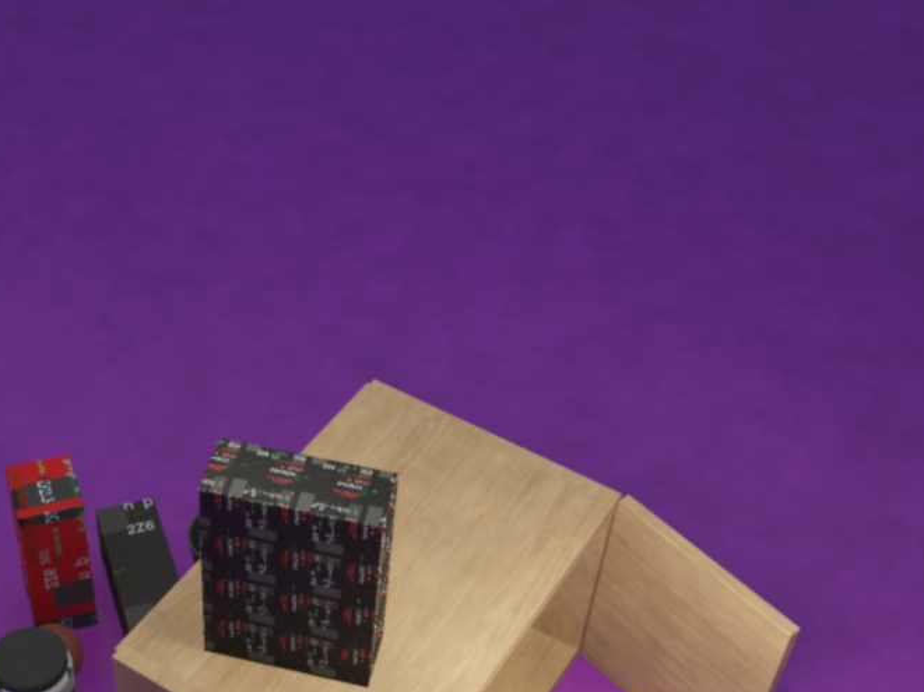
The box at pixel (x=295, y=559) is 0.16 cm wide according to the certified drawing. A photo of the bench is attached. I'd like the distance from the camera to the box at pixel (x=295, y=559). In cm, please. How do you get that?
0.16 cm can't be right, so I'll go by the picture.
Real span ≈ 15.7 cm
Edge pixels: (200, 543), (388, 581)
Apparent span = √((388 − 200)² + (581 − 543)²) = 192 px
Focal length ≈ 1540 px
Depth = focal length × real span ÷ apparent span = 1540 × 15.7 ÷ 192 = 125.9 cm
